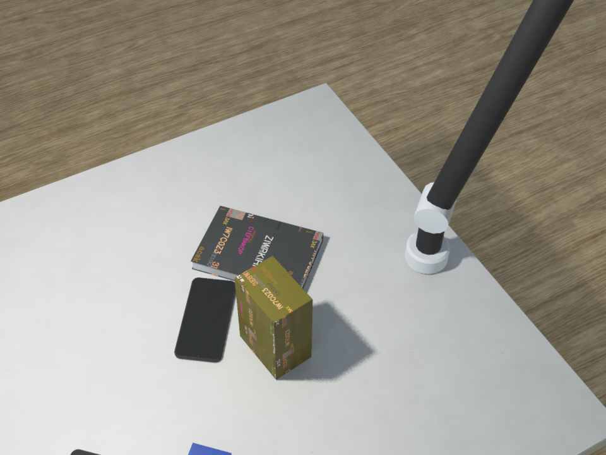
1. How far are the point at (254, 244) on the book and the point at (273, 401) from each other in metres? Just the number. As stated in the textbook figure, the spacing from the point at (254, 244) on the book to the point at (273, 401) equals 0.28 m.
0.28
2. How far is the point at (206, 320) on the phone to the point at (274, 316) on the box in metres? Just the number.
0.204
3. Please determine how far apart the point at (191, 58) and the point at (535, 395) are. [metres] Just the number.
1.885
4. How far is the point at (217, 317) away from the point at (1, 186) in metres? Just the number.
1.351
